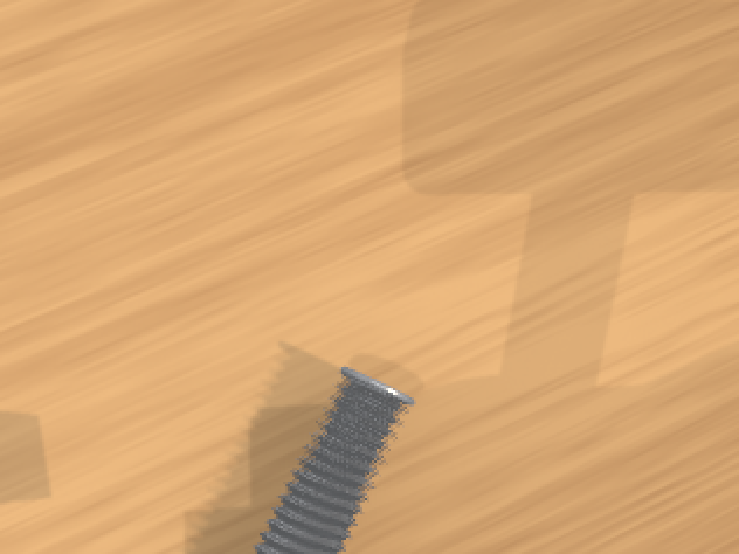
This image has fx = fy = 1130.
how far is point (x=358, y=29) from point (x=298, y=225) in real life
4.1 cm
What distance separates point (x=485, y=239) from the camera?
23.3 cm
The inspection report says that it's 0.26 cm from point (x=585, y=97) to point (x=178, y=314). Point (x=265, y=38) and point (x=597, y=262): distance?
8.1 cm
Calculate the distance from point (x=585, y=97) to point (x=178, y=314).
Roughly 9.5 cm. The 0.26 cm figure must have the wrong number or unit.
